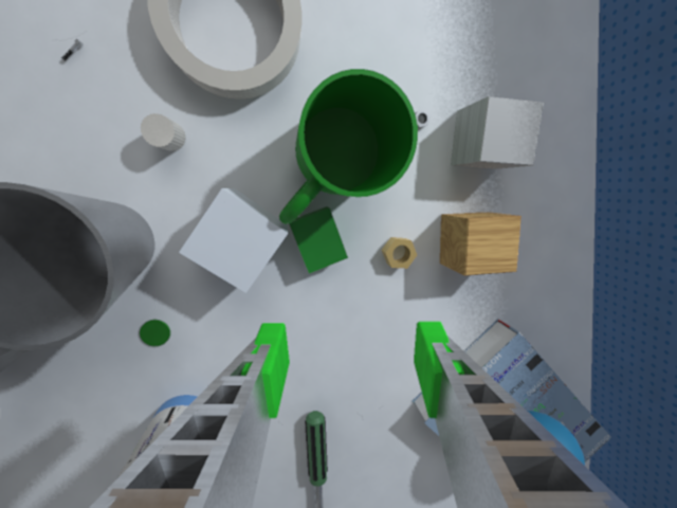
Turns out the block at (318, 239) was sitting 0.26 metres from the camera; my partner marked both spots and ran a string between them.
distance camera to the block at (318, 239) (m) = 0.26
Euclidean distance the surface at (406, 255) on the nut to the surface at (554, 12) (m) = 0.243
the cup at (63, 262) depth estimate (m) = 0.242
